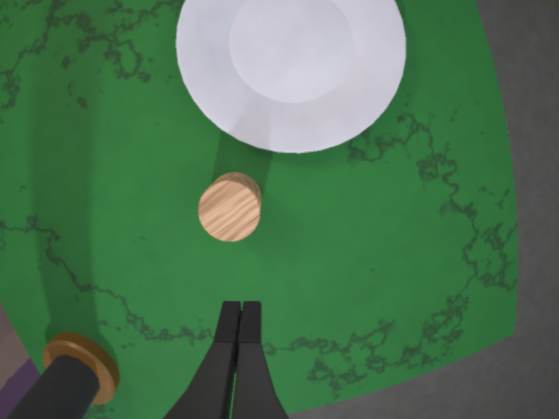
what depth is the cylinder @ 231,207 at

8.7 inches.

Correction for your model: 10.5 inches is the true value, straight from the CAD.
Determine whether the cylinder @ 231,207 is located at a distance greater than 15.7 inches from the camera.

No.

